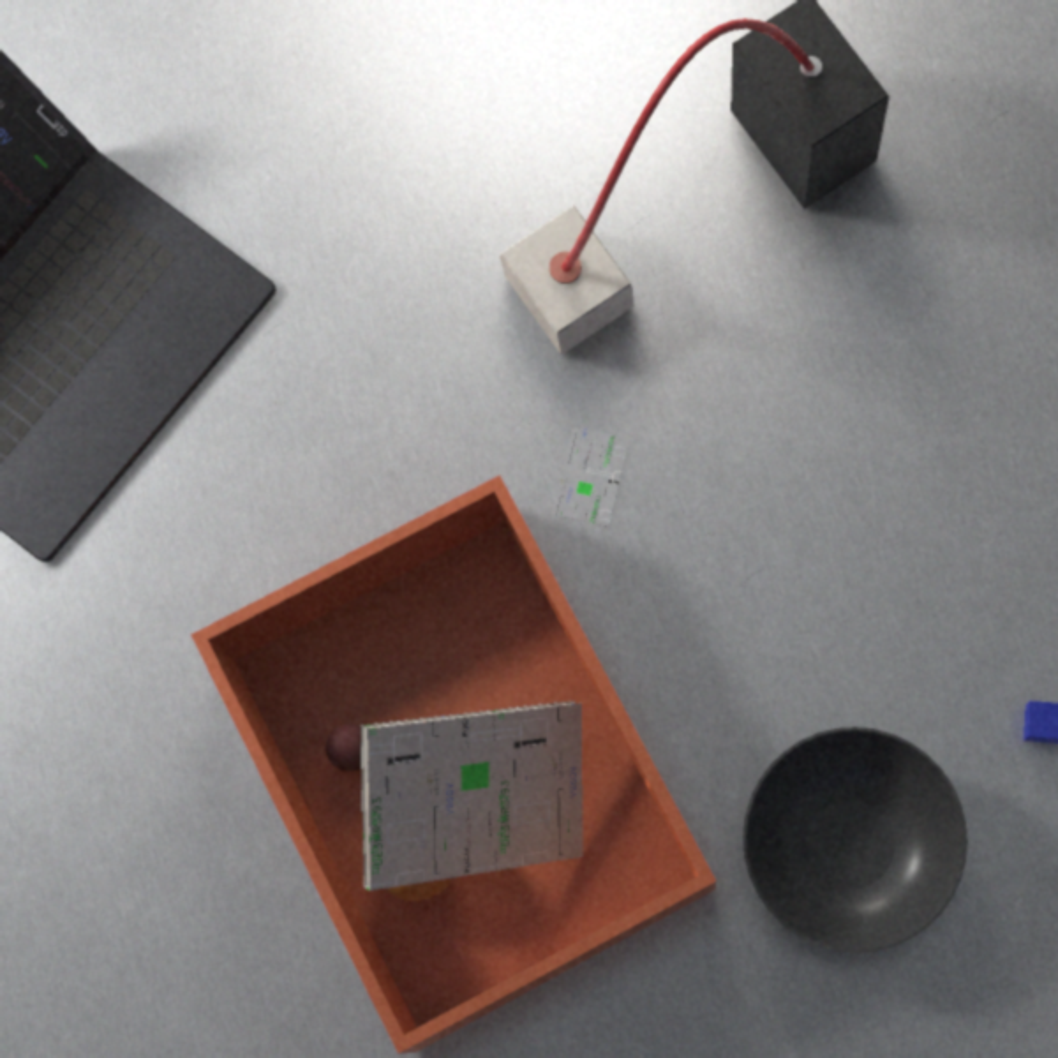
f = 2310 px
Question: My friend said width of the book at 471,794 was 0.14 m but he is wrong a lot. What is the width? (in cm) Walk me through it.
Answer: Depth ~ 198.6 cm
Edge pixels: (463, 715), (482, 871)
Size in the image = sqrt((482 - 463)**2 + (871 - 715)**2) = 157 px
Physical size = depth * size in the image / focal length = 198.6 * 157 / 2310 = 13.5 cm
